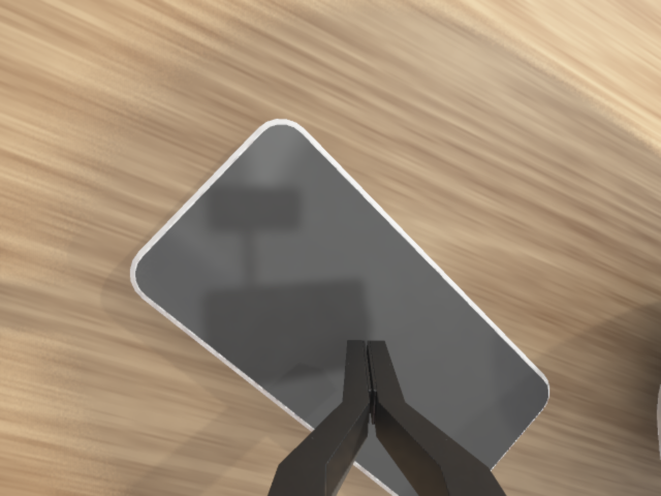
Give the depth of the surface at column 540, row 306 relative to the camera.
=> 5.9 inches.
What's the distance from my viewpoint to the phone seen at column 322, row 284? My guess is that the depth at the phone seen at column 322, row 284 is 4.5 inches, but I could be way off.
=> 4.8 inches.
